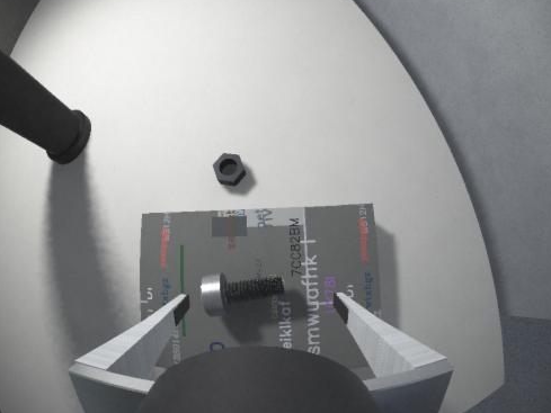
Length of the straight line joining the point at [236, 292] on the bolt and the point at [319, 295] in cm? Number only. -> 7.8
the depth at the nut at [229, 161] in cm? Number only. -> 29.6
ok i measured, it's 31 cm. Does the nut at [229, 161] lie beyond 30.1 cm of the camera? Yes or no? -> yes
